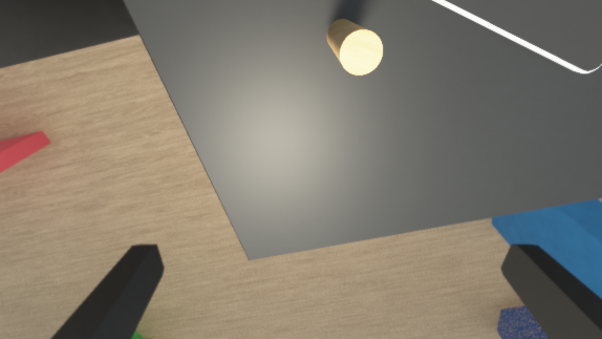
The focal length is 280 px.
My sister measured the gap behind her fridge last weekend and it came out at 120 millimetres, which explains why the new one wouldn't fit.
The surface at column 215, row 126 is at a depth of 236 millimetres.
